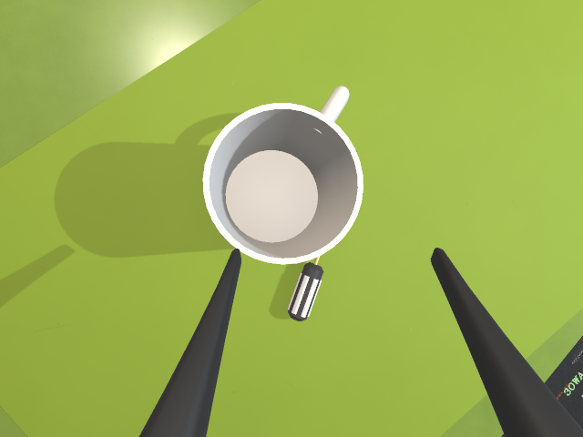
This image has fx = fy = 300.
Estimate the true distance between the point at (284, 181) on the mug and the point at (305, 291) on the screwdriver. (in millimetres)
89 mm
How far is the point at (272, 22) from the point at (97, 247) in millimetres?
226 mm
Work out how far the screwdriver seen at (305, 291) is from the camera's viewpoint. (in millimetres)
231 mm
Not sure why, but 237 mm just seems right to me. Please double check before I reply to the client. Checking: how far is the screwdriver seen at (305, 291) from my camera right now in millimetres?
231 mm
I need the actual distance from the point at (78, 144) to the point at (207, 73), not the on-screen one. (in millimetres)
111 mm
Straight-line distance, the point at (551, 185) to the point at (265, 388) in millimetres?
317 mm
